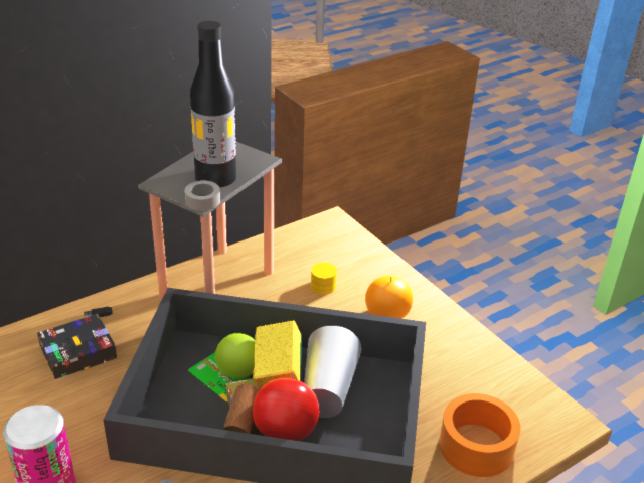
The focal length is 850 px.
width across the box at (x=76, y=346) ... 9.3 centimeters
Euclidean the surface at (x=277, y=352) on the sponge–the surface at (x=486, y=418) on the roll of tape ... 29.5 centimeters
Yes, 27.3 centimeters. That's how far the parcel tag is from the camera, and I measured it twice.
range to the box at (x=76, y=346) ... 120.1 centimeters
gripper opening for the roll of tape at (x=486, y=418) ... 9.4 centimeters
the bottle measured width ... 5.7 centimeters
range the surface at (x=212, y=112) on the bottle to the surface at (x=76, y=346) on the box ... 38.6 centimeters
